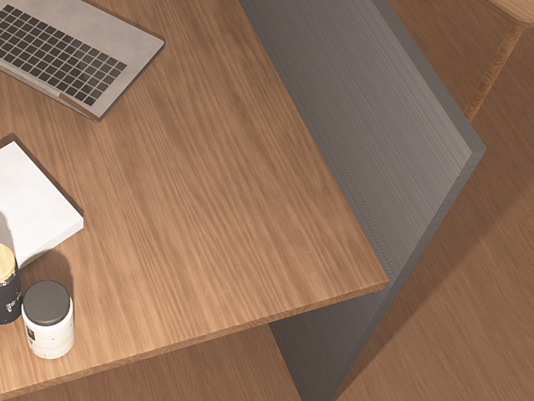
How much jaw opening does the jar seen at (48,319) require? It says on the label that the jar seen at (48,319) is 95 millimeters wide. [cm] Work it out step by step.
True size = 9.5 cm, as given
So the width is 9.5 cm.
